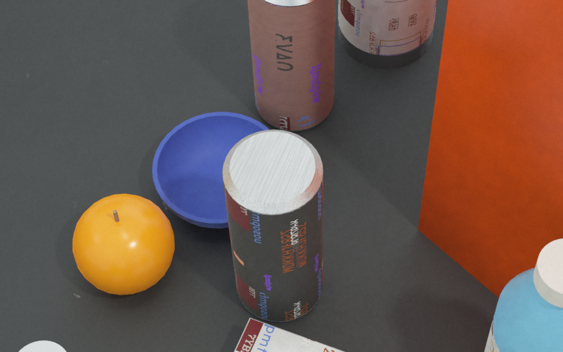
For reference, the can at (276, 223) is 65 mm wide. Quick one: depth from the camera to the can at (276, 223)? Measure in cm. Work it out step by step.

True span = 6.5 cm (from the question)
Edge pixels: (228, 225), (323, 225)
Span in the image = 323 - 228 = 95 px
Focal length ≈ 1220 px
Depth = focal length × true span / span in the image = 1220 × 6.5 / 95 = 83.5 cm
